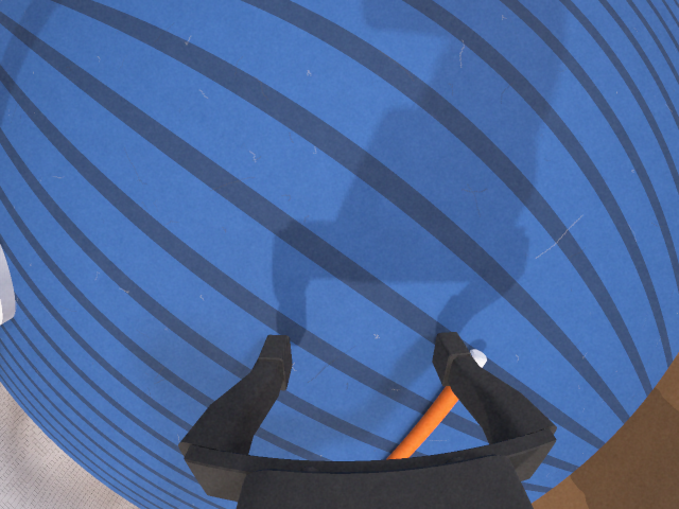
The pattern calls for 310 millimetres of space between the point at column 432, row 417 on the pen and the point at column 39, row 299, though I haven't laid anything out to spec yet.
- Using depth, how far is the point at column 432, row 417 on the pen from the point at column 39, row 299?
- Somewhere around 280 millimetres.
